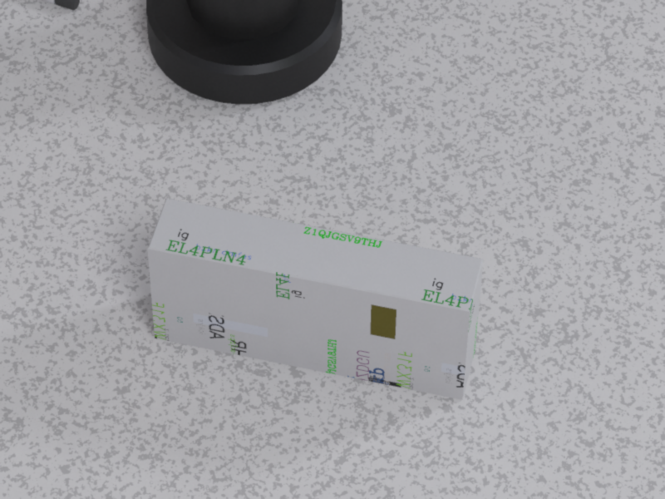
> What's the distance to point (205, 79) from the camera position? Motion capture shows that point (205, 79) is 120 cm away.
120 cm
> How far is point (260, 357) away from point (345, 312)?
6 cm
